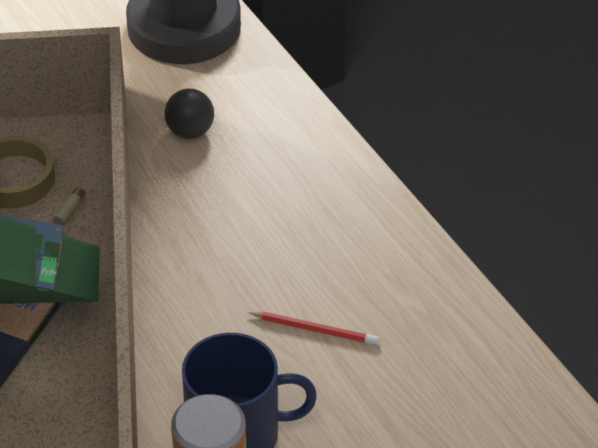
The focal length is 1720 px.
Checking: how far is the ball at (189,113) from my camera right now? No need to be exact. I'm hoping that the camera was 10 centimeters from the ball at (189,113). 192 centimeters
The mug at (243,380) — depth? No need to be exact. 168 centimeters
